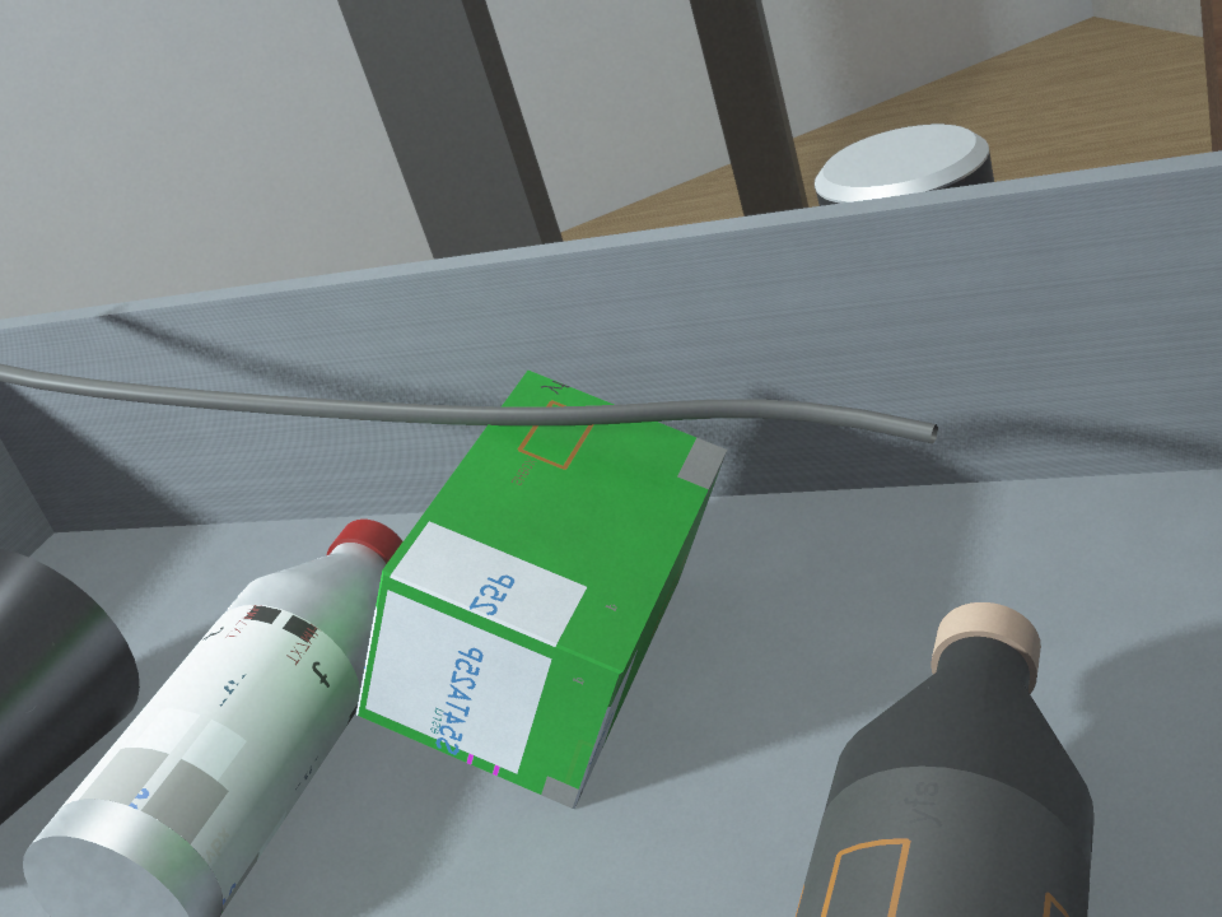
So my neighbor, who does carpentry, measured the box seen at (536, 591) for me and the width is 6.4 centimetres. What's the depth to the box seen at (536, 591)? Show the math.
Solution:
Actual size ≈ 6.4 cm, as given
Endpoints: (414, 527), (654, 631)
Apparent size = sqrt((654 - 414)^2 + (631 - 527)^2) = 262 px
Focal length ≈ 1430 px
Distance from the camera = focal length * actual size / apparent size = 1430 * 6.4 / 262 = 34.9 cm
